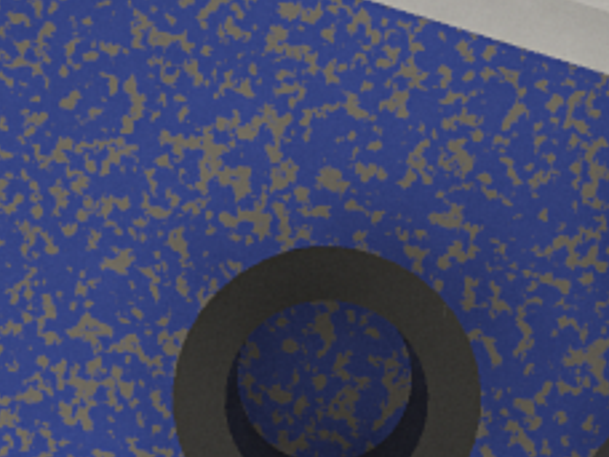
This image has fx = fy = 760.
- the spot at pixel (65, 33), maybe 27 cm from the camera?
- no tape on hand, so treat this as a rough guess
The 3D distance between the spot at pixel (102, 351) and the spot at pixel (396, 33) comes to 18.5 cm.
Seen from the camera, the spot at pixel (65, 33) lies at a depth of 33 cm.
